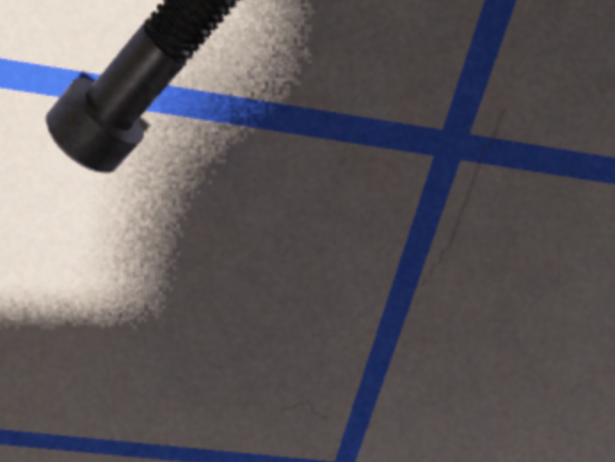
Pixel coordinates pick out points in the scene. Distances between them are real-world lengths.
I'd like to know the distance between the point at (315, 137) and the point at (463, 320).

0.035 m

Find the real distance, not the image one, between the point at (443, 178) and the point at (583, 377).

0.042 m

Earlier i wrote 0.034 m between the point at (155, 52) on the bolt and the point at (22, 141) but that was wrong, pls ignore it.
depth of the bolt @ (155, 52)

0.076 m

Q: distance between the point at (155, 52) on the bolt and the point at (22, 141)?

0.023 m

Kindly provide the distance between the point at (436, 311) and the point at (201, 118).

0.042 m

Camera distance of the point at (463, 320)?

0.105 m

